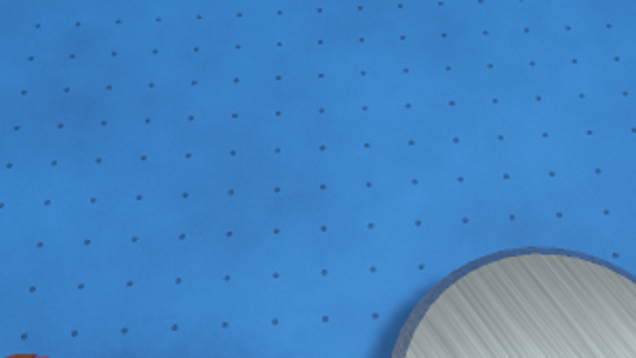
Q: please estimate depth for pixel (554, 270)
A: approx. 0.206 meters
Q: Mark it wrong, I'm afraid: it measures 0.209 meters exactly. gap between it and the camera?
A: 0.209 meters
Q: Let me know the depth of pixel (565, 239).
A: approx. 0.251 meters
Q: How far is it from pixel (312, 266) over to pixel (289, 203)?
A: approx. 0.025 meters
